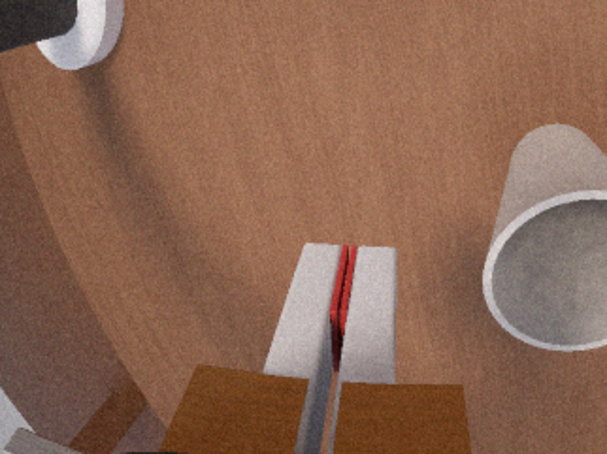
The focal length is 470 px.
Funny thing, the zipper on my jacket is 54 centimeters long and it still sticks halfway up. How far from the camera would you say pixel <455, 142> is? roughly 23.1 centimeters
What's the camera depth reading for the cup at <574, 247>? roughly 19.3 centimeters
